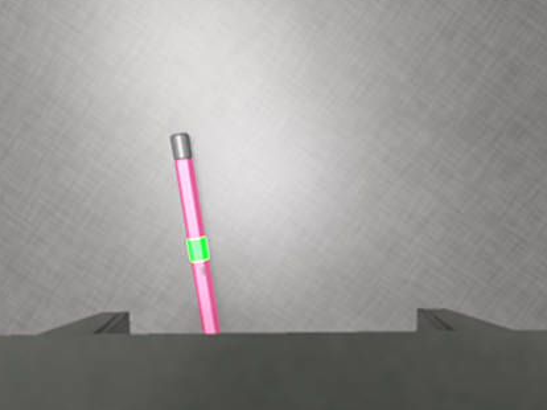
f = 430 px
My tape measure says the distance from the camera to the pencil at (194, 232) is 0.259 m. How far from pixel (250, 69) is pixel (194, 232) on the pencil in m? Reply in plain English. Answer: It comes to 0.102 m.
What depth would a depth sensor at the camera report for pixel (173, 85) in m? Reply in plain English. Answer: That's 0.26 m.
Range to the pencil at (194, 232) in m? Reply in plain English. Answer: No need to estimate: it's 0.259 m.
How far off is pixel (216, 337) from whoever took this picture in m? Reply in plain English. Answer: That's 0.075 m.
